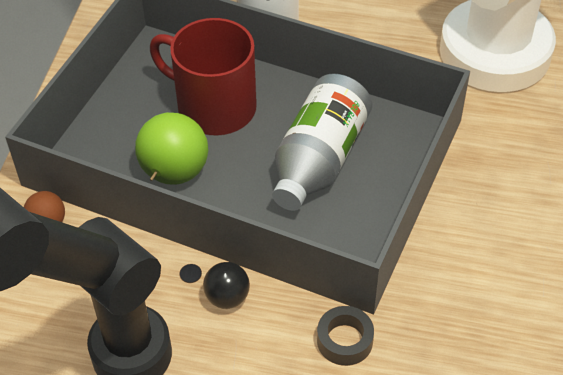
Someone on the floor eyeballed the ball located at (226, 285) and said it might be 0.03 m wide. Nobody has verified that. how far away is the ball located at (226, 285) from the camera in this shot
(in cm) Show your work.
True size ≈ 4.2 cm
Edges: (203, 285), (249, 285)
Size in pixels = 249 − 203 = 46 px
Focal length ≈ 1040 px
Depth = focal length × true size ÷ size in pixels = 1040 × 4.2 ÷ 46 = 95.0 cm
